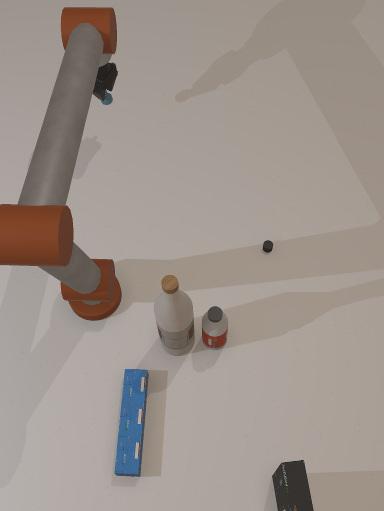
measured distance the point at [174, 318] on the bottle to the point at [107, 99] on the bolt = 0.607 m
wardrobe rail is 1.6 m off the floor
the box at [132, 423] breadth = 0.05 m
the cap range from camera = 1.407 m
